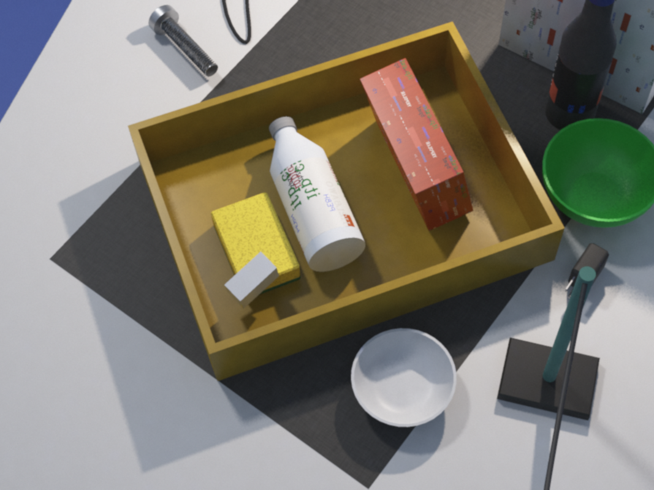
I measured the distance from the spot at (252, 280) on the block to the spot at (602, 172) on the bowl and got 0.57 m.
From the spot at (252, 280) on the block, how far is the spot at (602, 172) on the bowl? I get 0.57 m.
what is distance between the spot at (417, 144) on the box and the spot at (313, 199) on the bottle I get 0.17 m.
